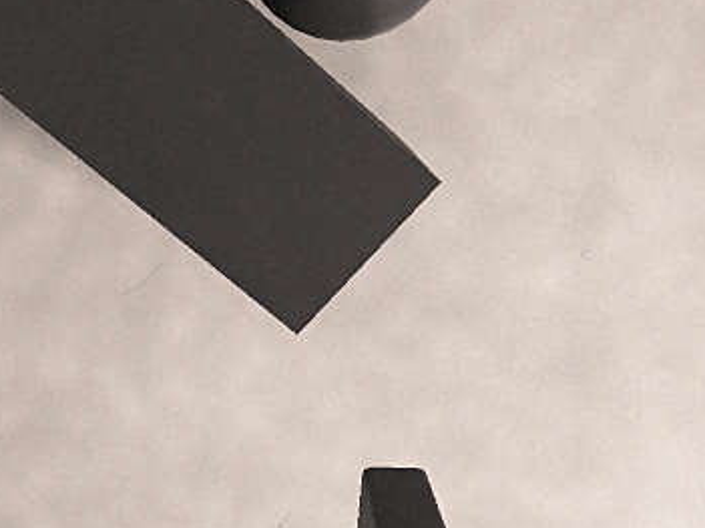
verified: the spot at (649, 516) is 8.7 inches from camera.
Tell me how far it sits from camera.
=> 8.7 inches
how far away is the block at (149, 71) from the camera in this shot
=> About 5.3 inches
